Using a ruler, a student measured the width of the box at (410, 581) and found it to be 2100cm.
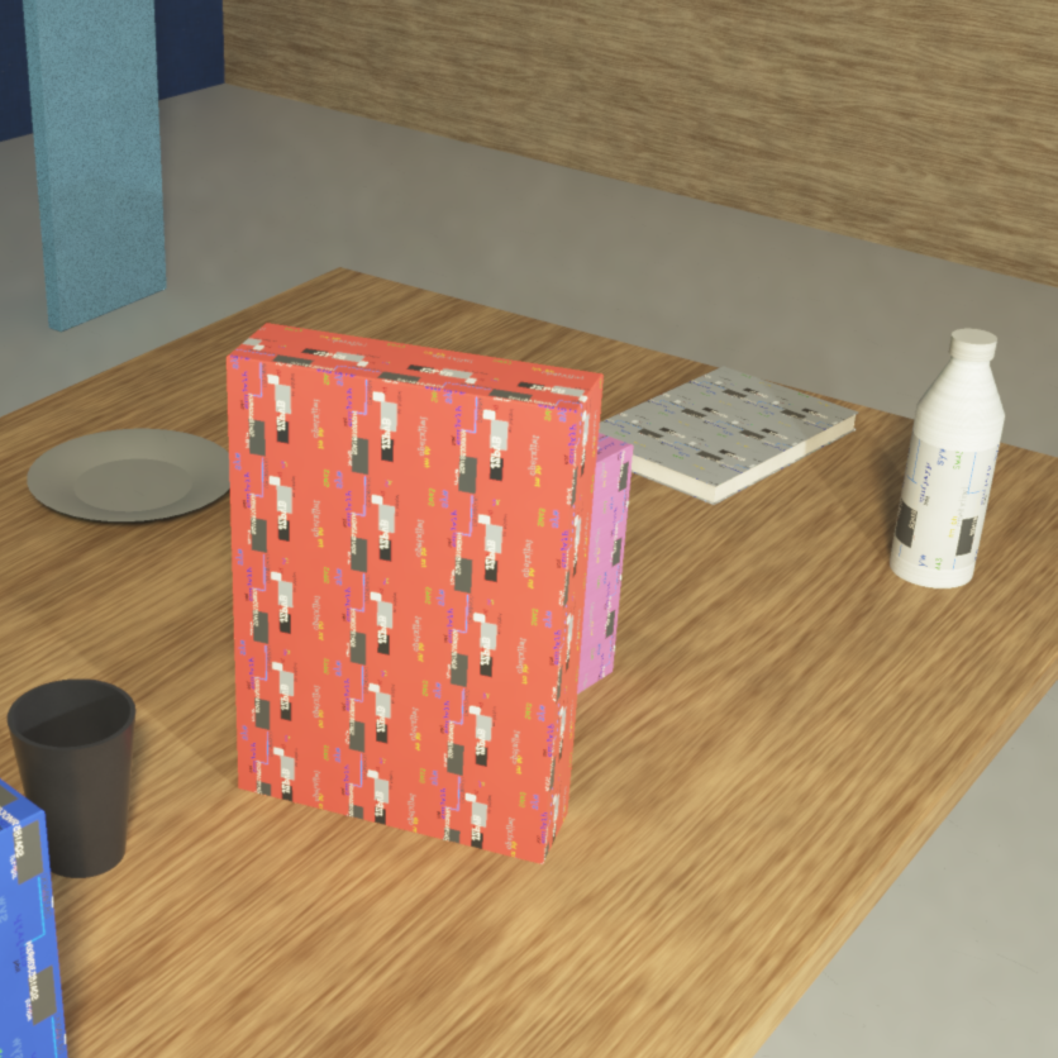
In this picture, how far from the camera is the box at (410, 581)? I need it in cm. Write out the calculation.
2100cm can't be right, so I'll go by the picture.
Physical size ≈ 20.0 cm
Endpoints: (233, 579), (583, 608)
Apparent size = √((583 - 233)² + (608 - 579)²) = 351 px
Focal length ≈ 1810 px
Distance from the camera = focal length × physical size / apparent size = 1810 × 20.0 / 351 = 103.1 cm
